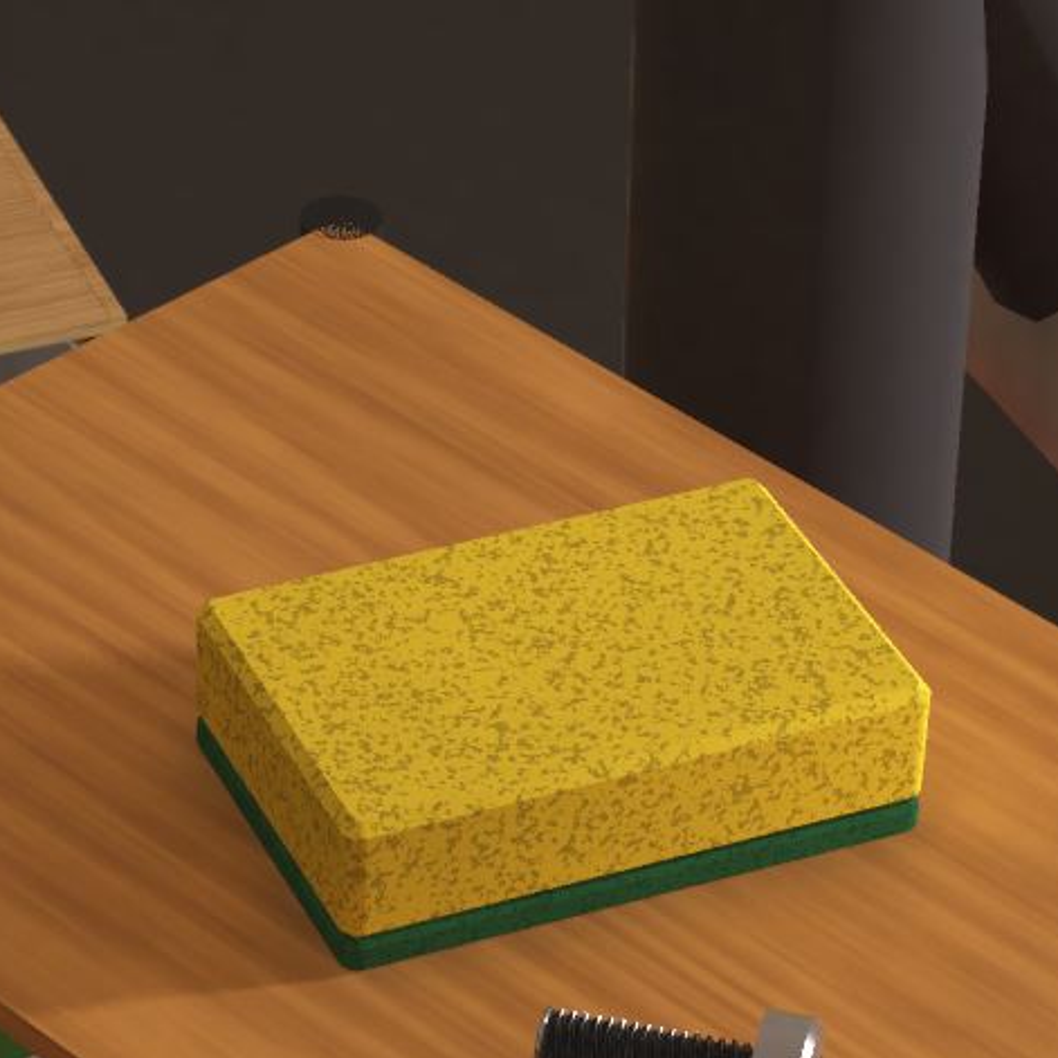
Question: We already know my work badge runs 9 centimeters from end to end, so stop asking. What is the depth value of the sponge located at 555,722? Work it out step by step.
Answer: Physical size ~ 10.8 cm
Edges: (233, 798), (882, 633)
Size in pixels = sqrt((882 - 233)**2 + (798 - 633)**2) = 670 px
Focal length ~ 5370 px
Distance = focal length * physical size / size in pixels = 5370 * 10.8 / 670 = 86.6 cm
